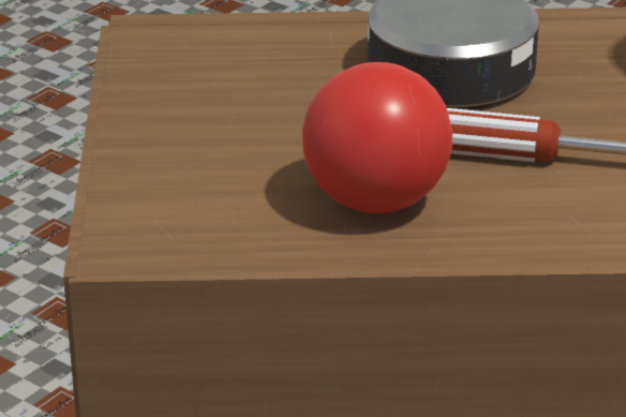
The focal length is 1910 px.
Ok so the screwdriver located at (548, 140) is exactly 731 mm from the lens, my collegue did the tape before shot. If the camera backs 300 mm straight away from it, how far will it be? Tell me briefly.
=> That comes to 1031 mm.
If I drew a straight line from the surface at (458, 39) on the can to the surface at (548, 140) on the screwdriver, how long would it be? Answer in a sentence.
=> The surface at (458, 39) on the can and the surface at (548, 140) on the screwdriver are 64 mm apart.
